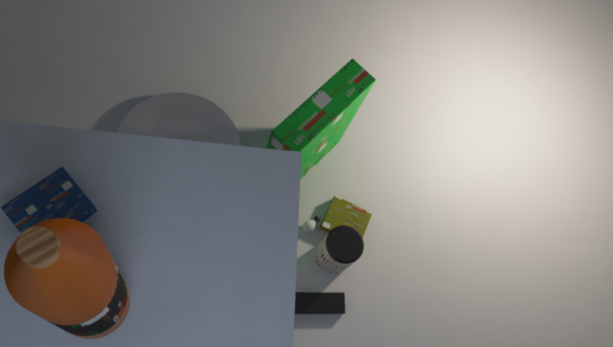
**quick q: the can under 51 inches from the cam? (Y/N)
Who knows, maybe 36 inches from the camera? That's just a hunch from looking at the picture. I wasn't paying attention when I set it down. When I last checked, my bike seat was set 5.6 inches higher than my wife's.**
Y

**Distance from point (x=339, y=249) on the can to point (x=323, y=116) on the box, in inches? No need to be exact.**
roughly 10 inches

